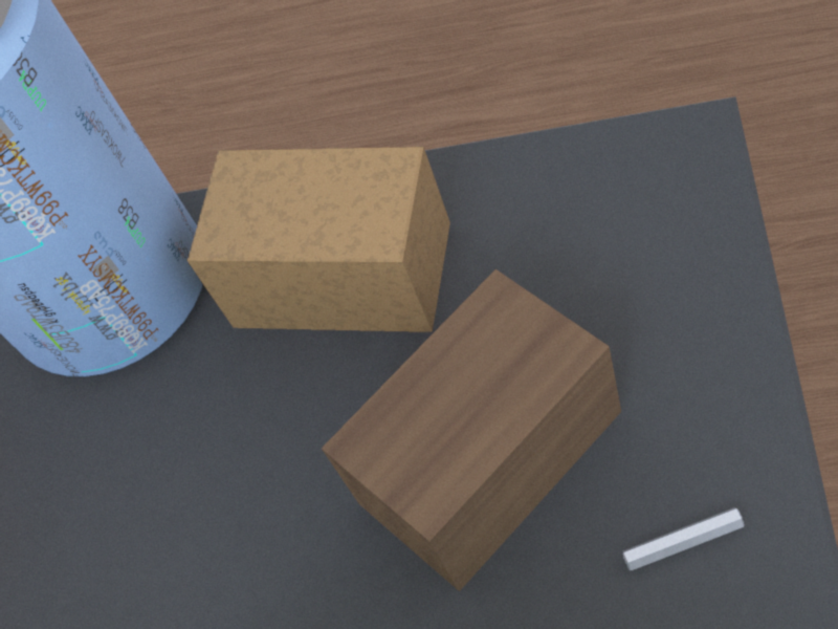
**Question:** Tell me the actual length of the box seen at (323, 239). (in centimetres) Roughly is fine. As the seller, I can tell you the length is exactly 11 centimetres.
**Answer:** It's 11 centimetres long.

